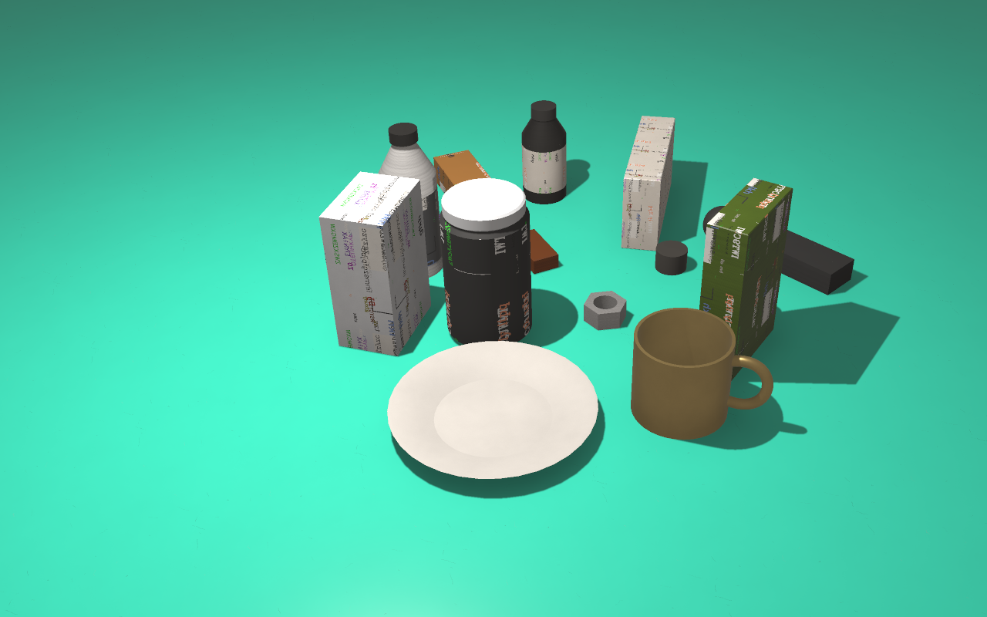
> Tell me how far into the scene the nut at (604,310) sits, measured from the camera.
~106.8 cm
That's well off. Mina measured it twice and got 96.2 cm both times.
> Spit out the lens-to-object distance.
96.2 cm
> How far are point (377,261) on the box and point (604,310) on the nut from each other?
~21.4 cm
